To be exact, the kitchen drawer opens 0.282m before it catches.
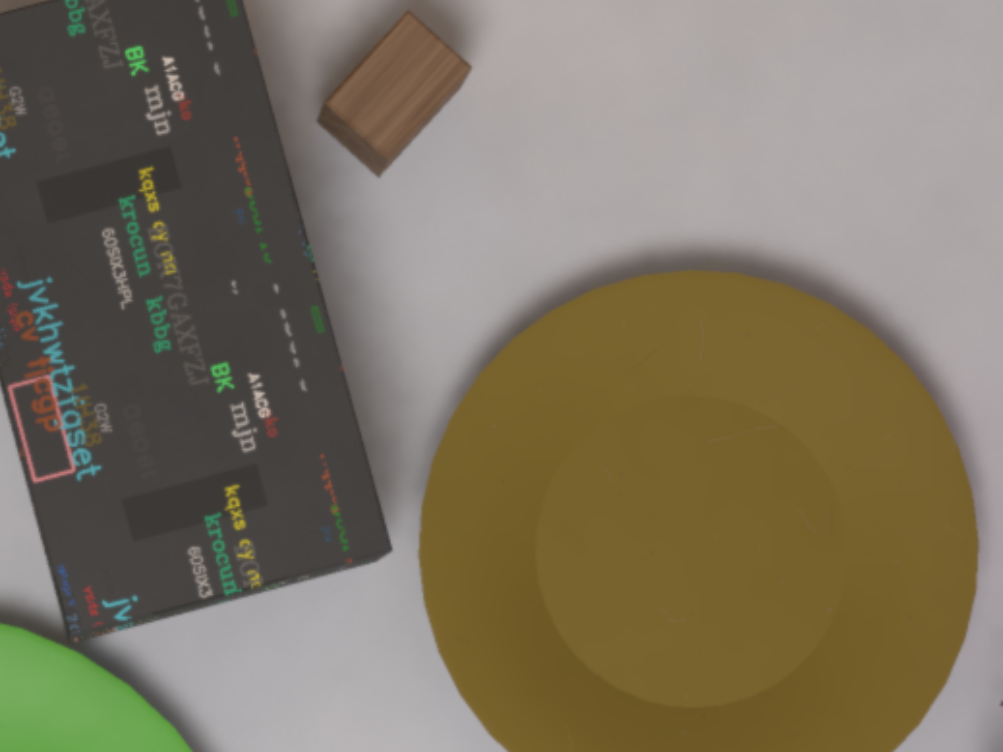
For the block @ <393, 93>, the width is 0.027m.
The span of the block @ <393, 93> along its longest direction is 0.043m.
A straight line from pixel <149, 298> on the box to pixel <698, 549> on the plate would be 0.192m long.
